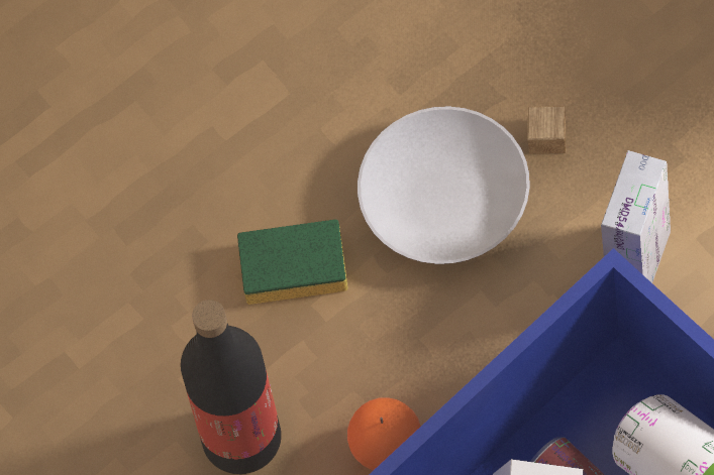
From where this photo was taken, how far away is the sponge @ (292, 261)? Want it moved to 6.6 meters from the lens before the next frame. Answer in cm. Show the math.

True size ≈ 9.8 cm
Edge pixels: (241, 268), (342, 254)
Size in pixels = √((342 - 241)² + (268 - 254)²) = 102 px
Focal length ≈ 5170 px
Distance from the camera = focal length × true size / size in pixels = 5170 × 9.8 / 102 = 496.7 cm
